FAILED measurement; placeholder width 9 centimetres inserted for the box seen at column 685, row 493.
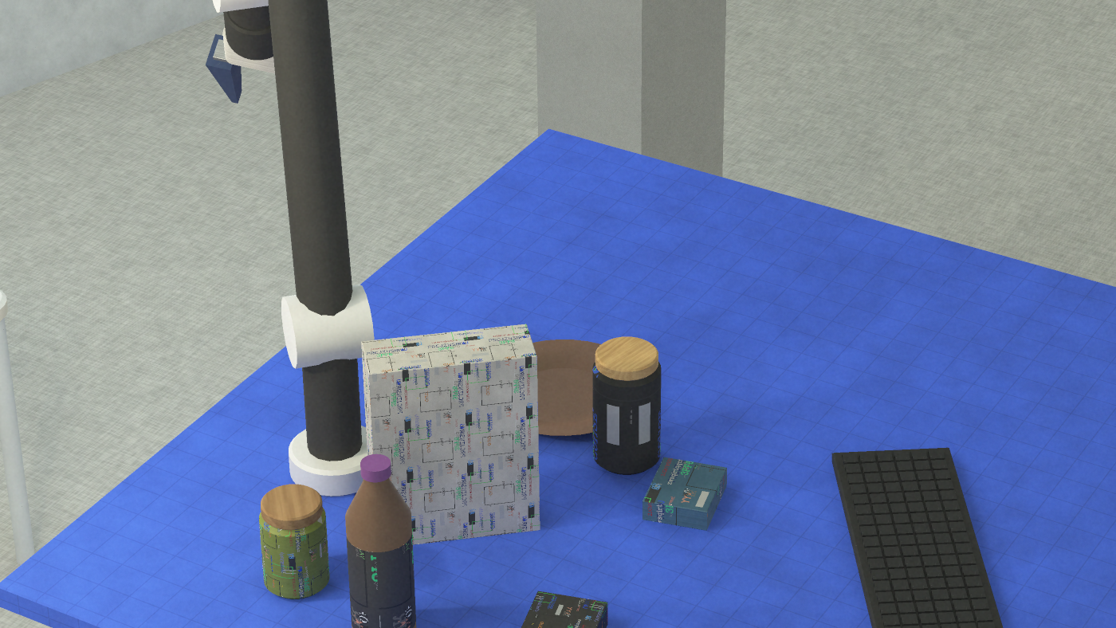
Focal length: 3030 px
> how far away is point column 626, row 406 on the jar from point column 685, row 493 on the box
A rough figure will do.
roughly 11 centimetres
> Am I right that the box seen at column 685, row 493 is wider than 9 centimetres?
no
